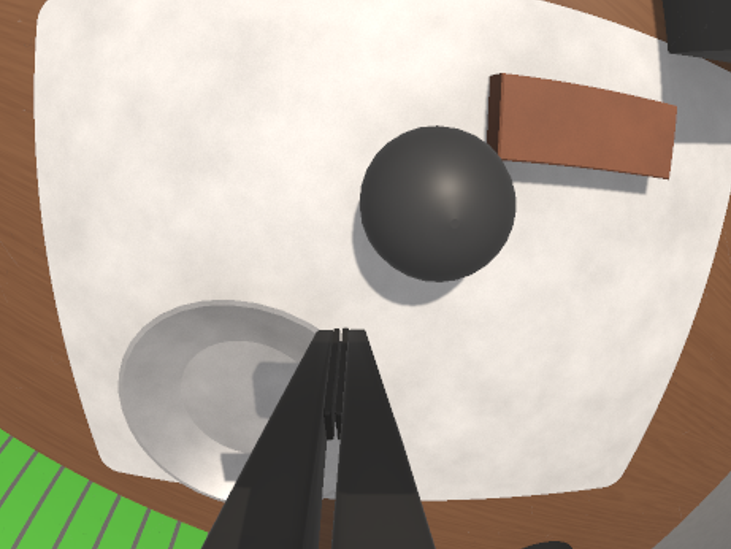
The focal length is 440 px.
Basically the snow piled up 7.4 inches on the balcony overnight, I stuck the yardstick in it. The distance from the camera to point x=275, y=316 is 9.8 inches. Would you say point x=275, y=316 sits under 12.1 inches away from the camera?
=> yes
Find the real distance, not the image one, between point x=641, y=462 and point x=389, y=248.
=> 14.3 inches
